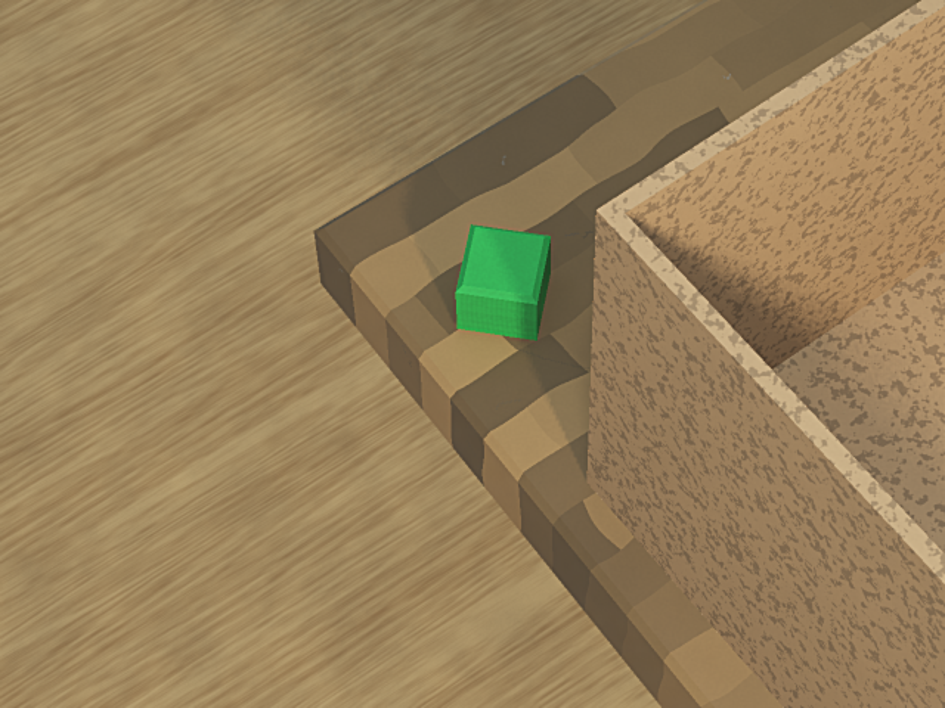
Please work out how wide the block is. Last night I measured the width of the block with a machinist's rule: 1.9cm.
1.9cm.
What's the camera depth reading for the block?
54.6cm.
